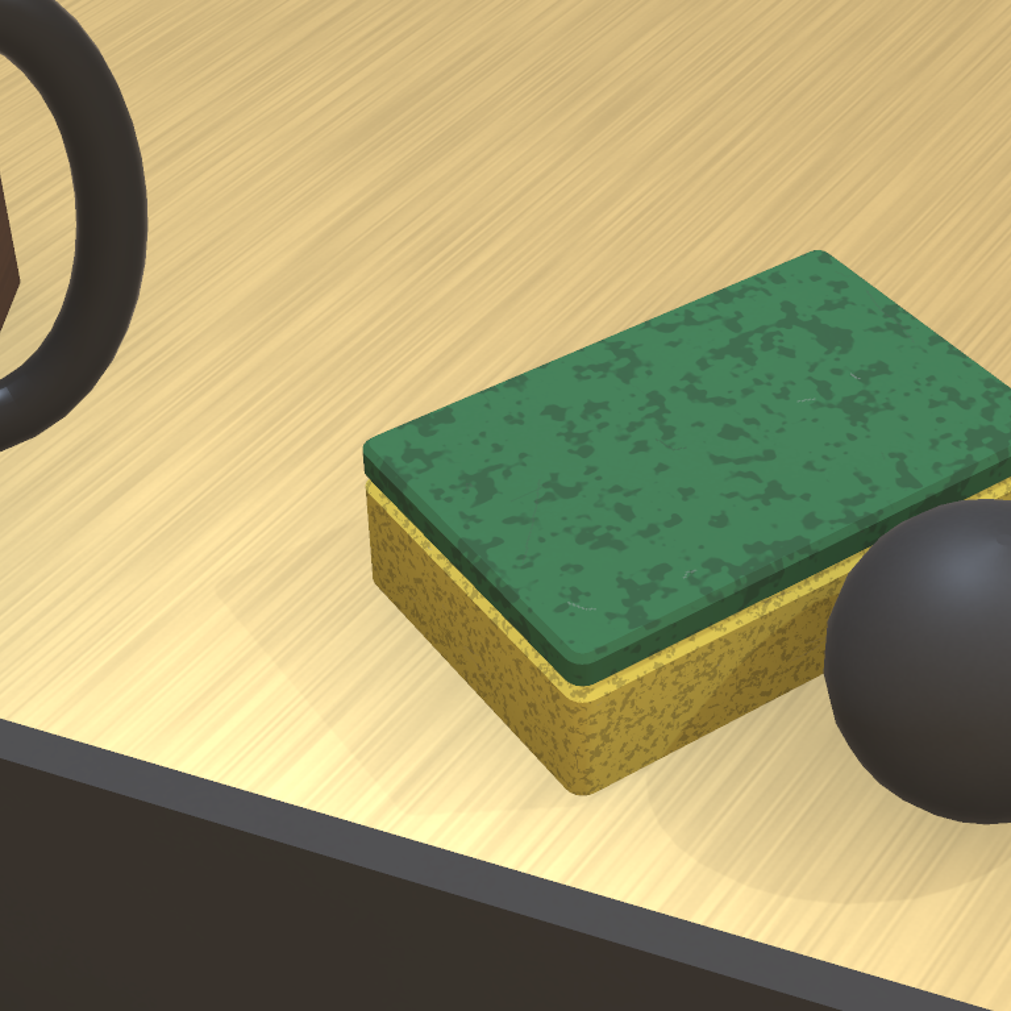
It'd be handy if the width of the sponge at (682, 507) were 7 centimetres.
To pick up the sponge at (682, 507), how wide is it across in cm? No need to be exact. 6
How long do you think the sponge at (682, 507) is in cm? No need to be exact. 9
